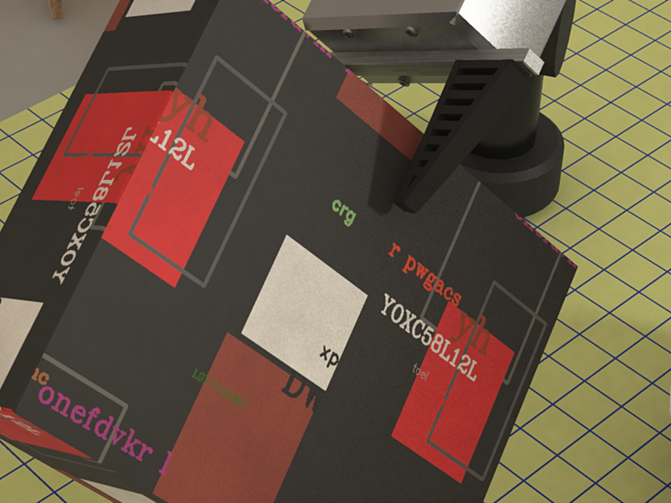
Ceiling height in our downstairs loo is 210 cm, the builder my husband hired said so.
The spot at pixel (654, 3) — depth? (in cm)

116.3

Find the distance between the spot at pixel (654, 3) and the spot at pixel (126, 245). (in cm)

70.6

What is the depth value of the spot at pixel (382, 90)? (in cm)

108.5

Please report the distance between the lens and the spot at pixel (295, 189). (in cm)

57.7

